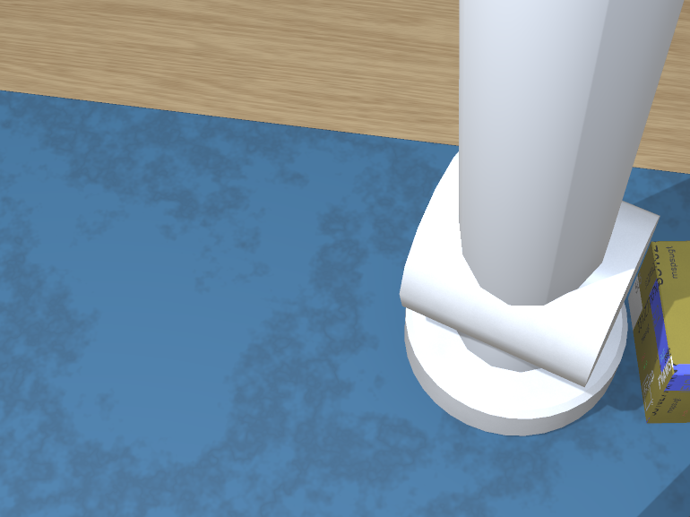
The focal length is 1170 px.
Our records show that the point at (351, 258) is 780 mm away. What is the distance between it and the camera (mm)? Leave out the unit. 780
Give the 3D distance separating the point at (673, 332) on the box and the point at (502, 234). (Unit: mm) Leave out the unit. 177
